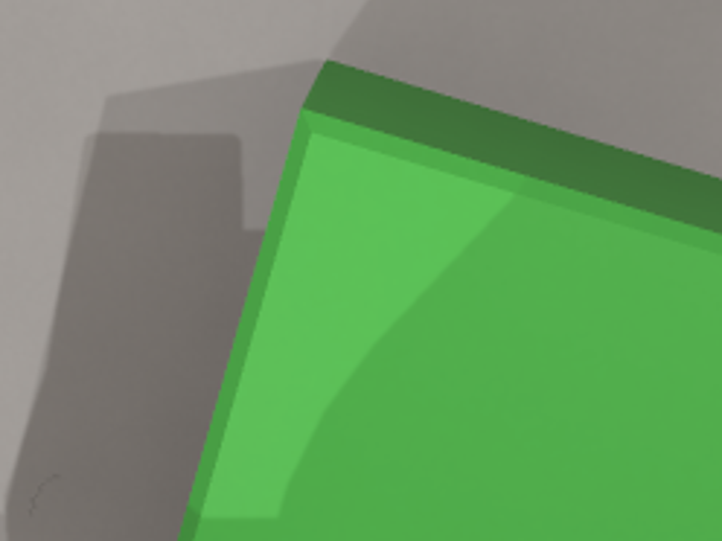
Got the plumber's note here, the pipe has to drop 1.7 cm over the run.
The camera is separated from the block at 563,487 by 9 cm.
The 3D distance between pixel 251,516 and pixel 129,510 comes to 4 cm.
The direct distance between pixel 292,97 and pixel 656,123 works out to 3 cm.
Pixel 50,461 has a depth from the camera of 12 cm.
